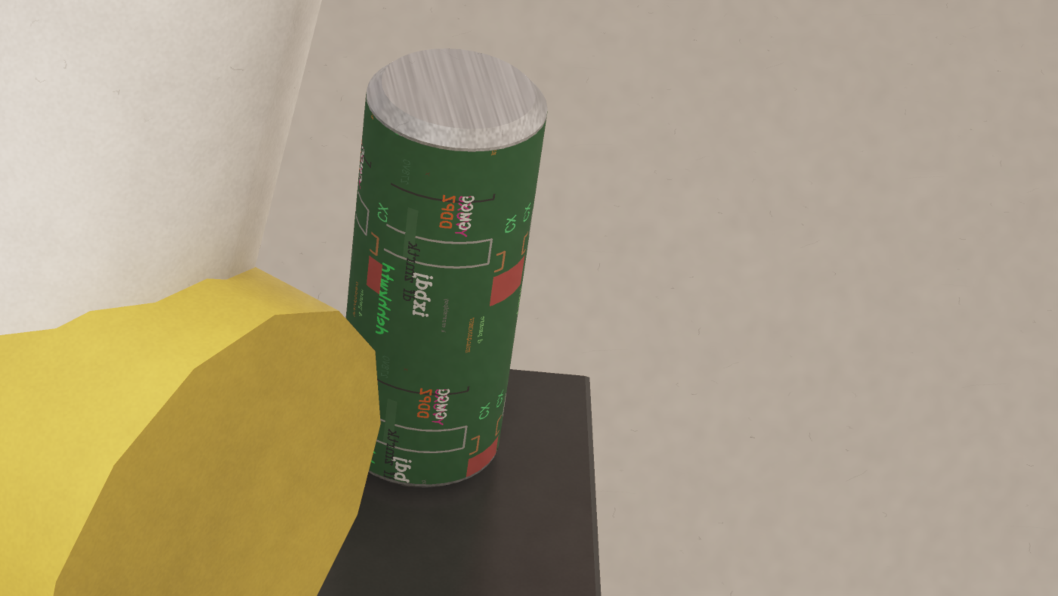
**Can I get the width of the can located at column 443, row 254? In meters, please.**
0.052

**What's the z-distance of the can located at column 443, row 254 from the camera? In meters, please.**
0.643

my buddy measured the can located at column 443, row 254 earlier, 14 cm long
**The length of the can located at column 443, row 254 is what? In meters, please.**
0.14

